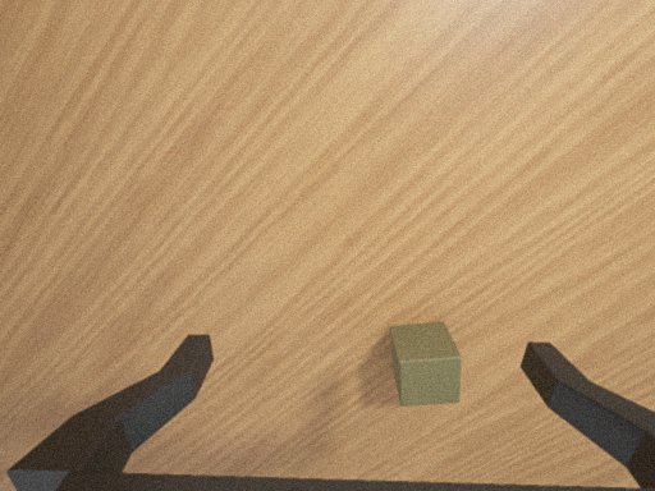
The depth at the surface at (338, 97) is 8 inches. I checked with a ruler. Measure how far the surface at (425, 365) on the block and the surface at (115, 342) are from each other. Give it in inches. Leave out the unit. 10
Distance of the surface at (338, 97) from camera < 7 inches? No.
